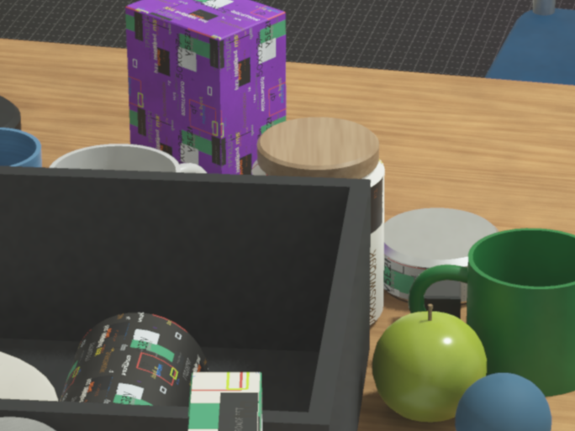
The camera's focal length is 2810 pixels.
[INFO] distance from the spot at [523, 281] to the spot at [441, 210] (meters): 0.12
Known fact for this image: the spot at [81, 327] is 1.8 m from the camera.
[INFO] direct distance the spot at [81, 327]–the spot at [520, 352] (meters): 0.28
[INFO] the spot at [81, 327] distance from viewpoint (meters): 1.8
